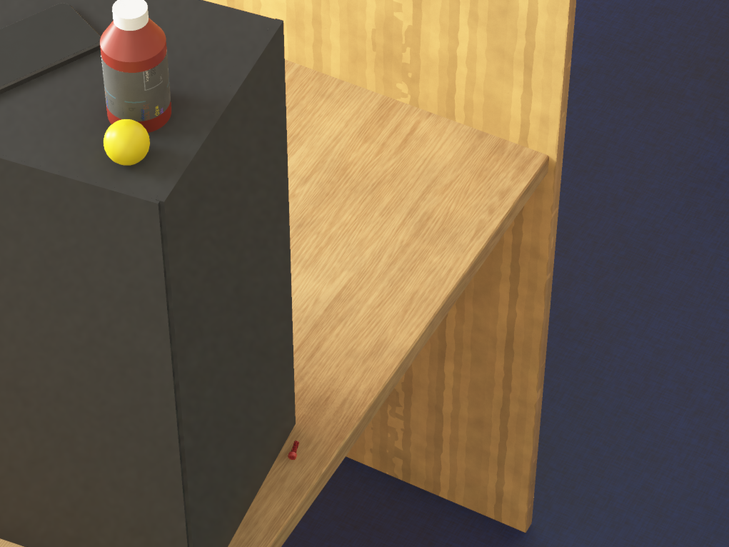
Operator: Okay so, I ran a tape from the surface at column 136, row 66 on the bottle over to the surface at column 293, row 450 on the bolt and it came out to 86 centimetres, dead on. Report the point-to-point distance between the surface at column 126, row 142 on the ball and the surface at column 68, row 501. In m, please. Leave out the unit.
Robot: 0.66
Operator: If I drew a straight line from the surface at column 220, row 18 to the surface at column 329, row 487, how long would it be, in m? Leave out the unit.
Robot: 1.83
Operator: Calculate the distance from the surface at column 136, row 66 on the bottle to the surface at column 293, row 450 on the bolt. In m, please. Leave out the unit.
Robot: 0.86
